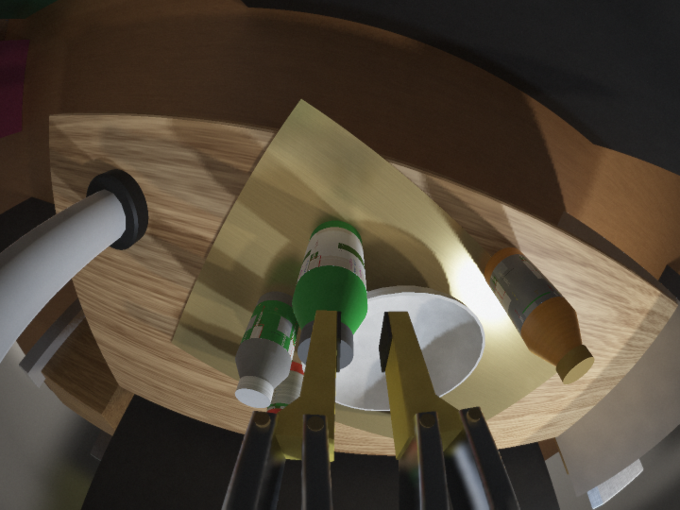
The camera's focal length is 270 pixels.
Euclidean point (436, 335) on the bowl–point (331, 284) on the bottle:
19.8 cm
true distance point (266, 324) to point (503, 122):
92.5 cm
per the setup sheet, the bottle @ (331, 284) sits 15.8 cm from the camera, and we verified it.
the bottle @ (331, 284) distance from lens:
15.8 cm
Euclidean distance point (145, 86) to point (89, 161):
78.6 cm
